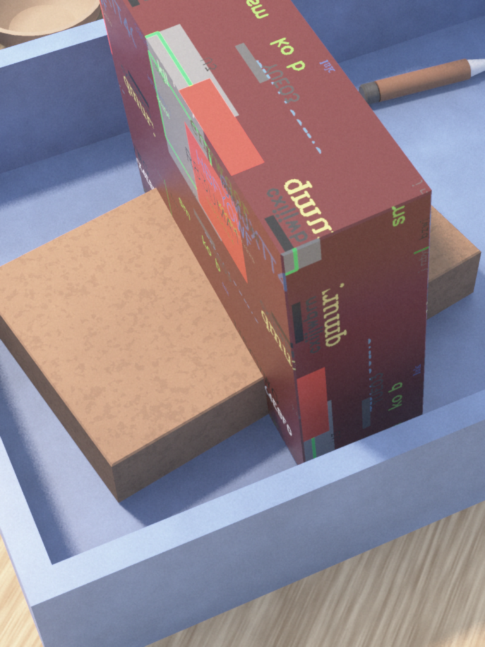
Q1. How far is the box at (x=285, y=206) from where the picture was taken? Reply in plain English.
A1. Around 46.8 centimeters.

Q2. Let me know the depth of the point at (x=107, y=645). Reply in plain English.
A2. Estimated at 53.3 centimeters.

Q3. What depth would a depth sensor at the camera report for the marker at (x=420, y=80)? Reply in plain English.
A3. Depth: 73.7 centimeters.

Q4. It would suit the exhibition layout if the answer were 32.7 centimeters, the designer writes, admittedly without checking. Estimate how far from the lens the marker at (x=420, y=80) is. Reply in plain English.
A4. It's roughly 73.7 centimeters from the lens.

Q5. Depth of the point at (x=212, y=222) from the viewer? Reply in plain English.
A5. It's about 55.2 centimeters away.

